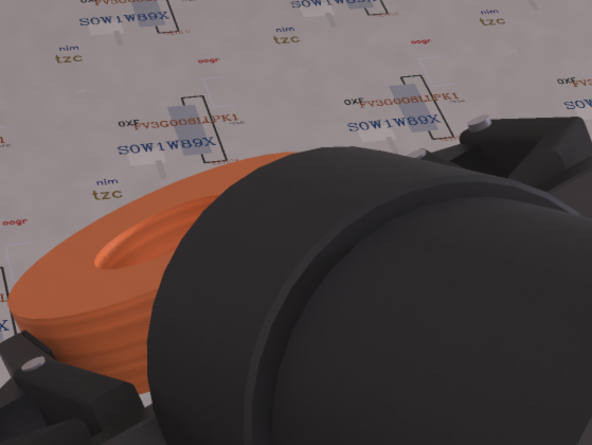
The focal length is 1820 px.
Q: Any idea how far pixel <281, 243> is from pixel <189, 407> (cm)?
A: 3.1 cm
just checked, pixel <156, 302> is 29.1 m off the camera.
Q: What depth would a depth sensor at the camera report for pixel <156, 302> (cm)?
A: About 29.1 cm, going by the photo. Is 29.1 m a typo?
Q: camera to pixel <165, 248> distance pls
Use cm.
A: 39.2 cm
